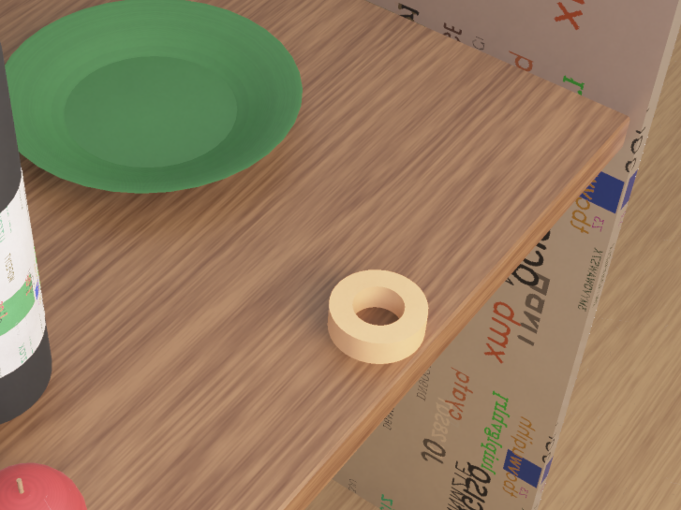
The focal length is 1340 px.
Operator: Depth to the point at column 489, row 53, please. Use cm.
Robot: 102.8 cm
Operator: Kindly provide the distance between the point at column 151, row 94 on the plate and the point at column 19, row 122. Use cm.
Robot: 10.1 cm
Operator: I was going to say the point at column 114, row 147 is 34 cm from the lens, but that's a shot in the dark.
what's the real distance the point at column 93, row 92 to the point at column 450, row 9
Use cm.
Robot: 27.6 cm
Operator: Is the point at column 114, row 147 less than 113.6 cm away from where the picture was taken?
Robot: Yes
